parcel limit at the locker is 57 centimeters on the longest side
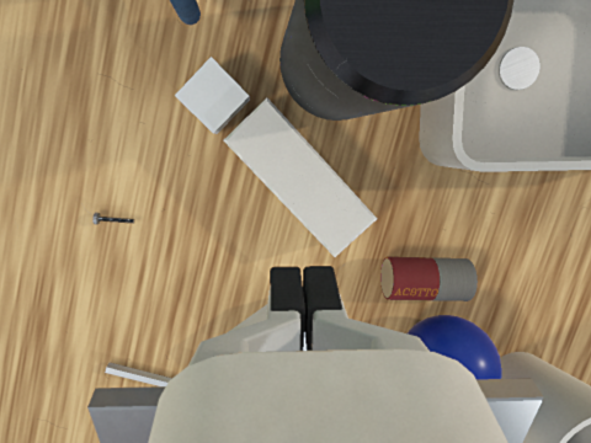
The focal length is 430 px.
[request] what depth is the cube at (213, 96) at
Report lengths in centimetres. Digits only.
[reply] 22
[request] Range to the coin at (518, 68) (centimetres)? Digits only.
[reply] 26
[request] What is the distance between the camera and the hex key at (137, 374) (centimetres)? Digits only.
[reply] 27
